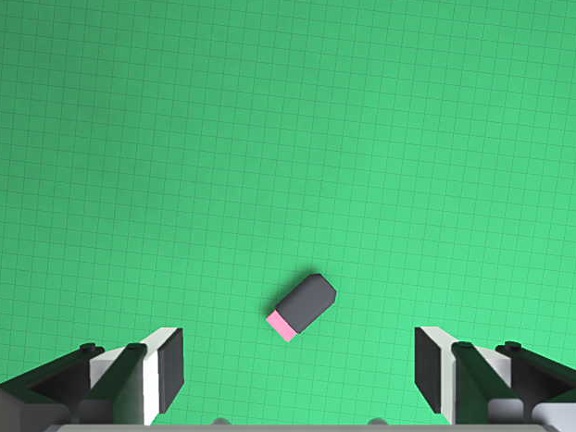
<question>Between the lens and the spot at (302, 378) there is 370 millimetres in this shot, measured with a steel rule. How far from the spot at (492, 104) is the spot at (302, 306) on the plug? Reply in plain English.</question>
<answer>268 millimetres</answer>
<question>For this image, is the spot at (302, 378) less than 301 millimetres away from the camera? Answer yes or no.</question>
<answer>No</answer>
